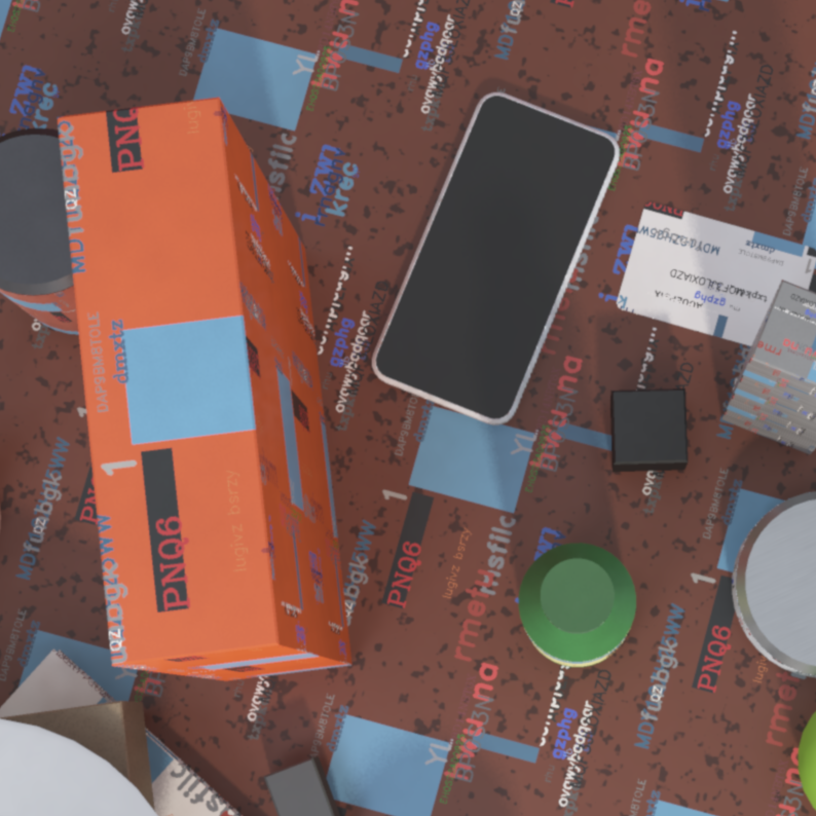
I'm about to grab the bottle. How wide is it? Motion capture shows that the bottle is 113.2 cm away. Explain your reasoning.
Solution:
Distance from the camera: about 113.2 cm (from the question)
Opposite edges: (523, 577), (628, 630)
Apparent span = sqrt((628 - 523)^2 + (630 - 577)^2) = 118 px
Focal length: about 2320 px
Real span = distance from the camera * apparent span / focal length = 113.2 * 118 / 2320 = 5.8 cm
